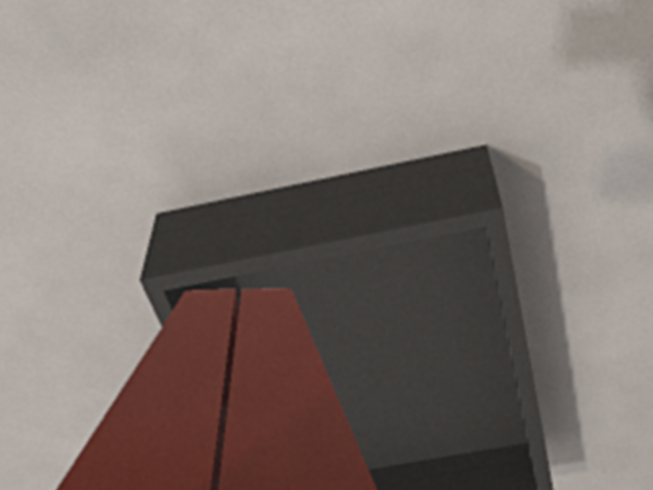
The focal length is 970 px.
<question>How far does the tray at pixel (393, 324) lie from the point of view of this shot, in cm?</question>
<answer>Estimated at 32 cm.</answer>
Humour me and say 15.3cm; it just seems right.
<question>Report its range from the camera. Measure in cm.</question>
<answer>The camera is 32 cm from the tray at pixel (393, 324).</answer>
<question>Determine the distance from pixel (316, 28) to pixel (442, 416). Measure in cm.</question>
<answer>The distance is about 15.5 cm.</answer>
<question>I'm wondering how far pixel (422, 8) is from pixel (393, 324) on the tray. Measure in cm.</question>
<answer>Around 11.1 cm.</answer>
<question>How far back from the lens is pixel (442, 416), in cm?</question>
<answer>Close to 34.7 cm.</answer>
